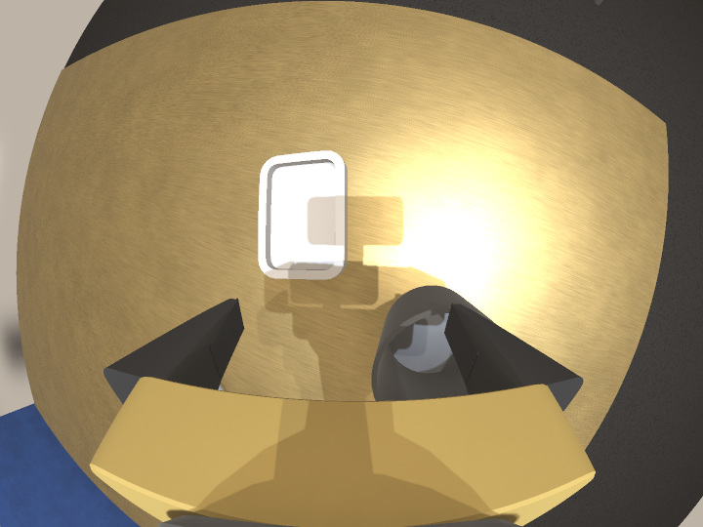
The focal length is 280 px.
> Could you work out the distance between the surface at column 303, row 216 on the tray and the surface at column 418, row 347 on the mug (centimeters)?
Estimated: 15.2 centimeters.
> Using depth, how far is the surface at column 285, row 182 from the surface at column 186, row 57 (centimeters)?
It comes to 26.9 centimeters.
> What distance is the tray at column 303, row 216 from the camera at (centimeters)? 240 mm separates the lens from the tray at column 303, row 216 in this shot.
No need to estimate: it's 24 centimeters.
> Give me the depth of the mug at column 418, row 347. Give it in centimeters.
Depth: 22.6 centimeters.
